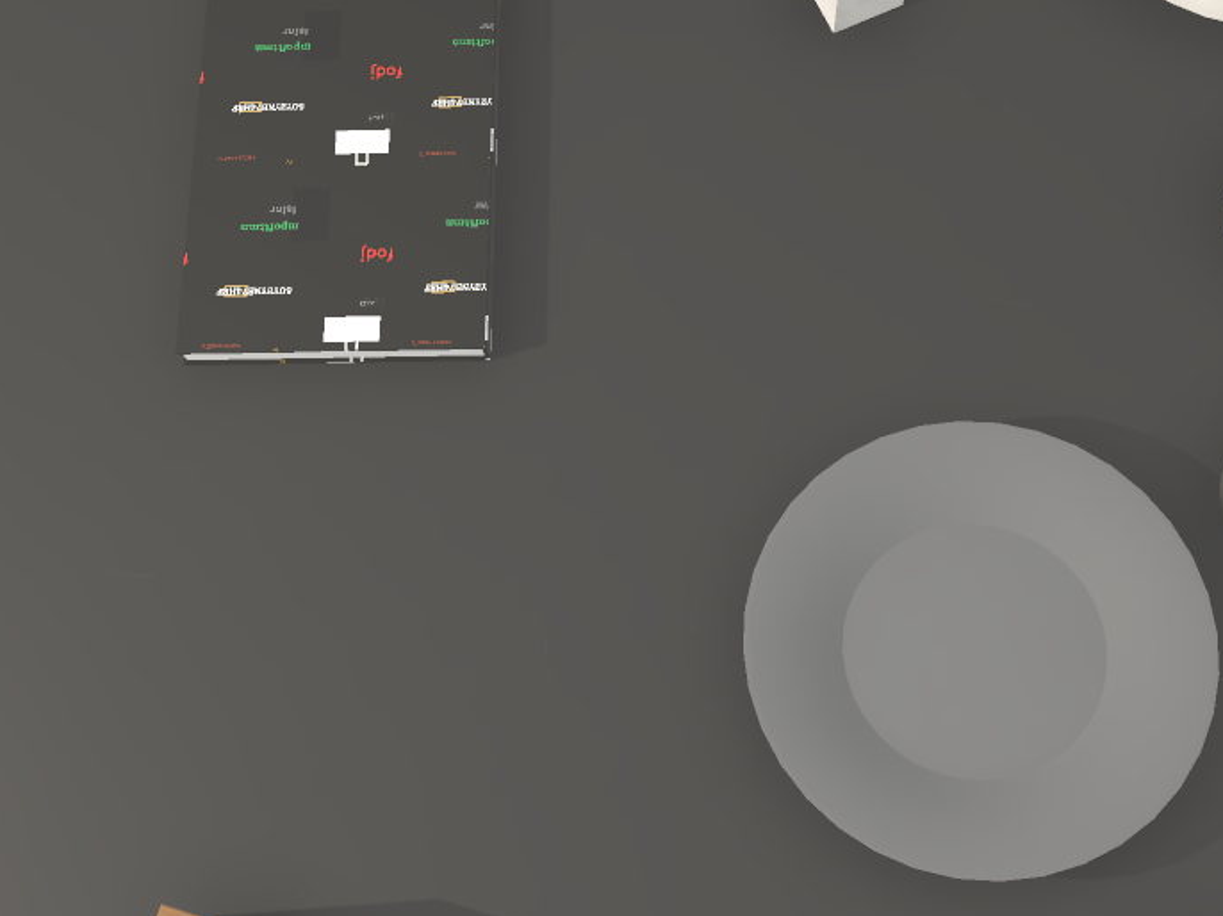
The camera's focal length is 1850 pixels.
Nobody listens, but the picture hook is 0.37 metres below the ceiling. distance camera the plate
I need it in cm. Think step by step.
Actual size ≈ 18.1 cm
Opposite edges: (812, 482), (1151, 821)
Size in pixels = √((1151 − 812)² + (821 − 482)²) = 479 px
Depth = focal length × actual size / size in pixels = 1850 × 18.1 / 479 = 69.9 cm
